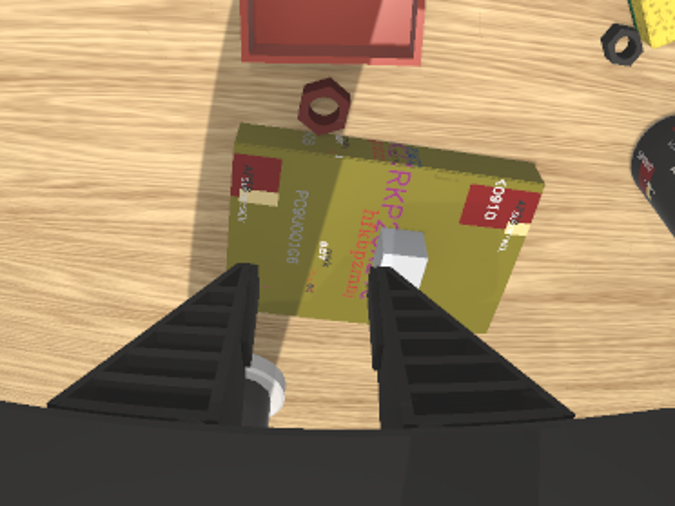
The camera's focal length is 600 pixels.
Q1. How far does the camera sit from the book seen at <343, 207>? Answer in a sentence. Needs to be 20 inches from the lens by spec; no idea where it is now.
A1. The z-distance from the camera to the book seen at <343, 207> is 16.4 inches.

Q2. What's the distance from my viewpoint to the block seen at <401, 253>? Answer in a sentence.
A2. The block seen at <401, 253> sits 16 inches from the camera.

